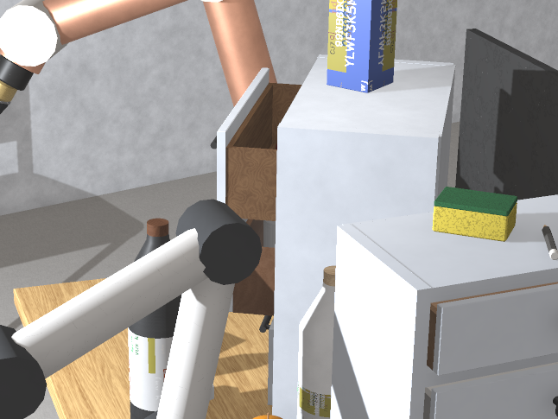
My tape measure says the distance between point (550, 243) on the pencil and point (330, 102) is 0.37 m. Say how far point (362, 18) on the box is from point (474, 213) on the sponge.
0.36 m

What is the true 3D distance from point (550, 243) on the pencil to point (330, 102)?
0.37 m

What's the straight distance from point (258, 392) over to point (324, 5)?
2.38 m

